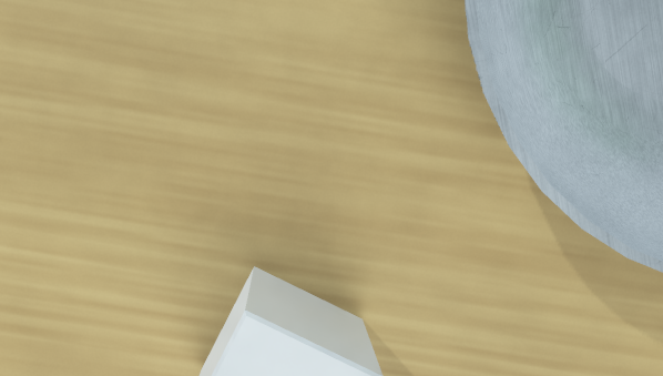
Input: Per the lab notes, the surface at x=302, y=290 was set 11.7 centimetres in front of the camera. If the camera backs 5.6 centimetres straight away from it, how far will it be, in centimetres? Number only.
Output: 17.3
